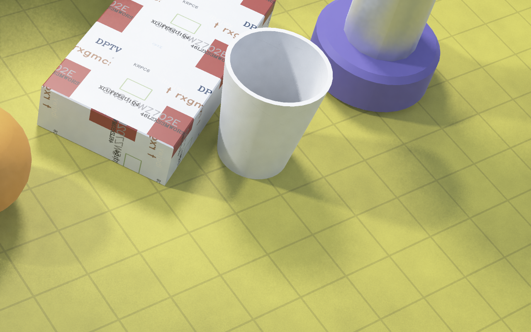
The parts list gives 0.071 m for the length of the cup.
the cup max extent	0.071 m.
